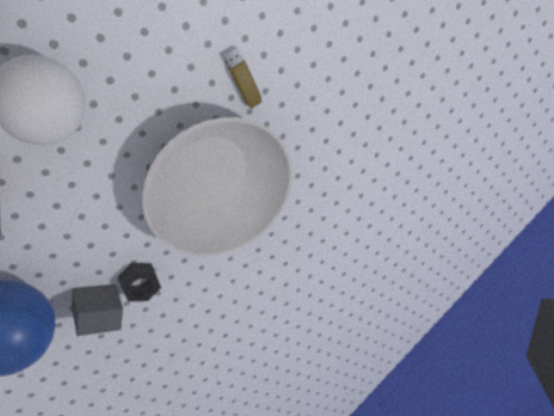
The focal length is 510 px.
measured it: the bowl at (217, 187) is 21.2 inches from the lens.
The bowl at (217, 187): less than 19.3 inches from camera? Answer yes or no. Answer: no
